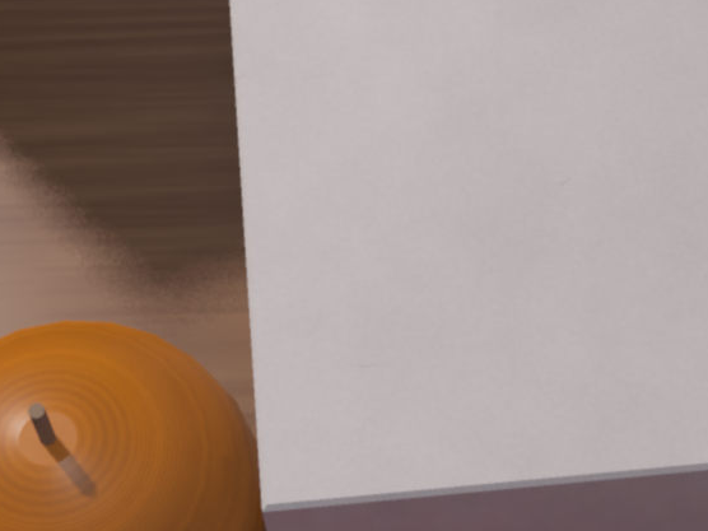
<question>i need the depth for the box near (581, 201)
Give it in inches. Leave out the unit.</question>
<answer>14.2</answer>
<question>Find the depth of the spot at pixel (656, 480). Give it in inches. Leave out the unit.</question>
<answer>13.4</answer>
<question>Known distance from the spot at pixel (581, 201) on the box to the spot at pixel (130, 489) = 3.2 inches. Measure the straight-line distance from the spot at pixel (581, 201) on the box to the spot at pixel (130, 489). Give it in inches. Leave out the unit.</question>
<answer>3.2</answer>
